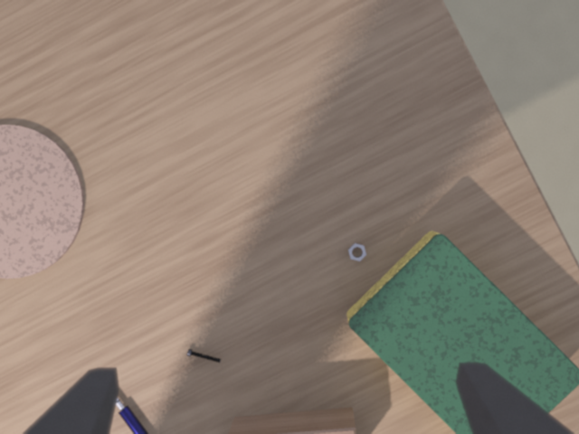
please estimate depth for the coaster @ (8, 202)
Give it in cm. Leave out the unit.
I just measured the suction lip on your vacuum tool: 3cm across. 39
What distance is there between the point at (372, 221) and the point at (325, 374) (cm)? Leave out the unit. 10
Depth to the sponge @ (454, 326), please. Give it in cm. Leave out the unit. 35
